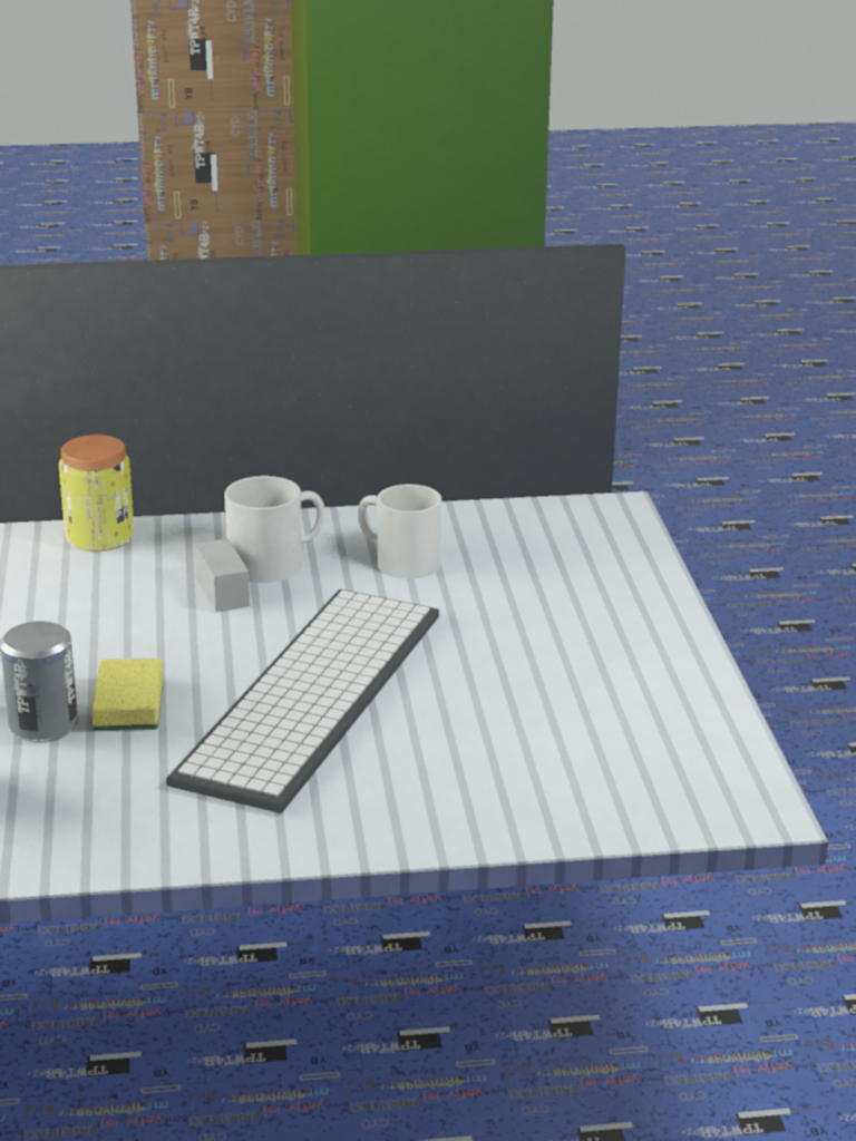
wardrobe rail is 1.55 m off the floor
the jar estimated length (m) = 0.14
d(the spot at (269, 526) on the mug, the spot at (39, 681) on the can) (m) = 0.42
